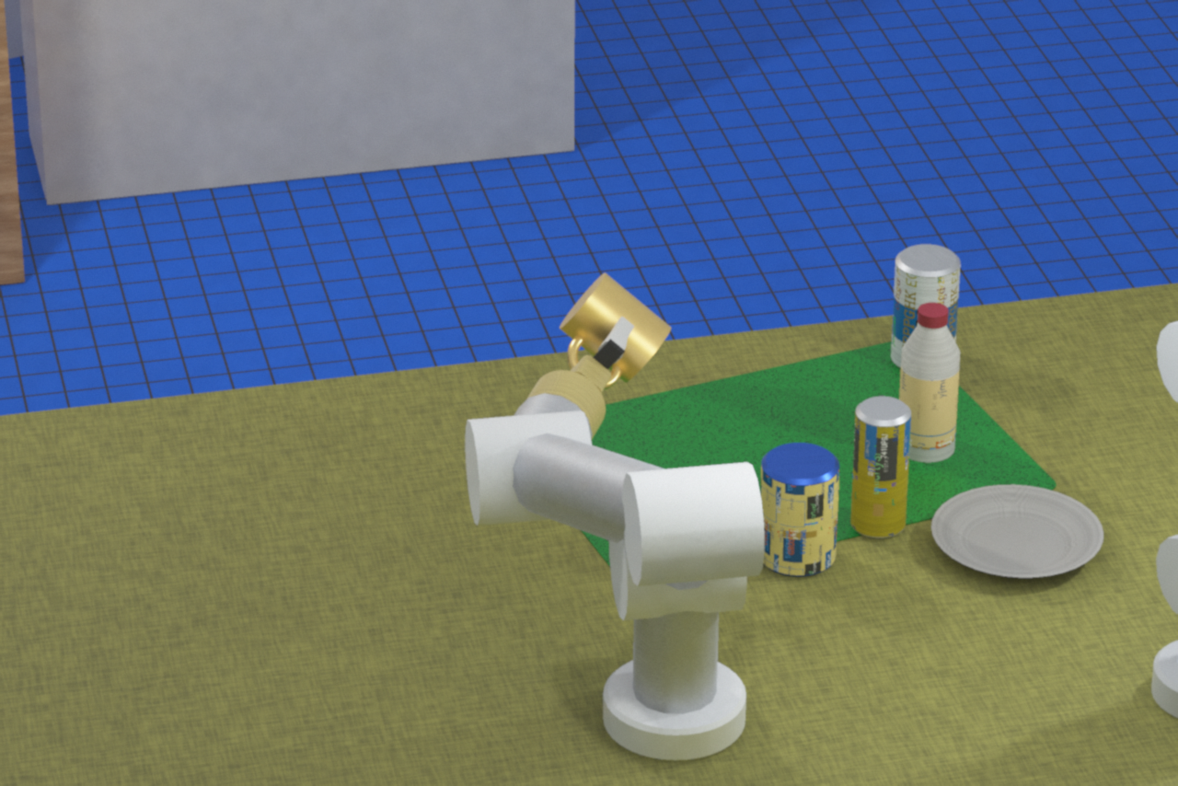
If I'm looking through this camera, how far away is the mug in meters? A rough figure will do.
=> 4 meters.
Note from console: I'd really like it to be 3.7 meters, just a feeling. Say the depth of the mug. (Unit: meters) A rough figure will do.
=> 4 meters.
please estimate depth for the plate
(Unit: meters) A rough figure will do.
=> 4 meters.
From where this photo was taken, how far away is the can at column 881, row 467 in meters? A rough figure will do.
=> 4 meters.
